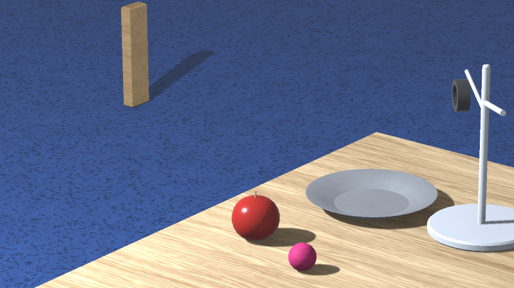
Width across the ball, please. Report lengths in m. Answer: 0.04 meters
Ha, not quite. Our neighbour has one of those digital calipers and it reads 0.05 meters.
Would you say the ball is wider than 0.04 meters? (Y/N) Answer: Y
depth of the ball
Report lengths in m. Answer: 3.91 meters
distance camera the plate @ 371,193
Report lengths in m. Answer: 4.29 meters
